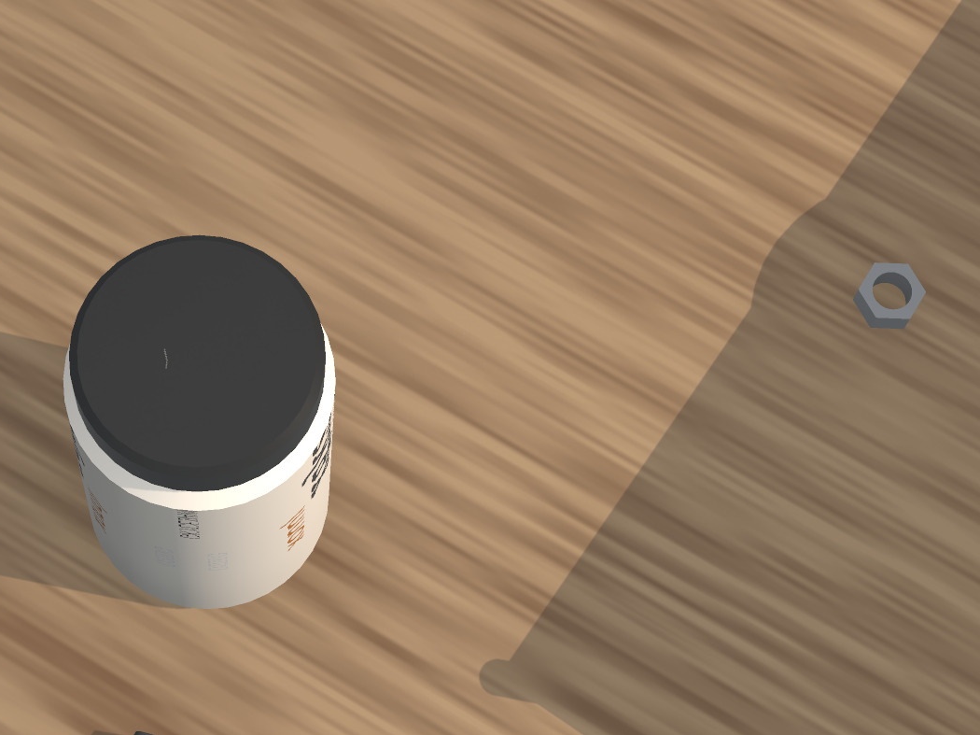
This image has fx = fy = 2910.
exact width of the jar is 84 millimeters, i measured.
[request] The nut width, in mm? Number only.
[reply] 21
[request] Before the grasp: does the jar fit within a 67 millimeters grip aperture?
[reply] no
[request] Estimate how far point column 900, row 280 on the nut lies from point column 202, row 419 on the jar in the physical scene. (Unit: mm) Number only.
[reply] 317
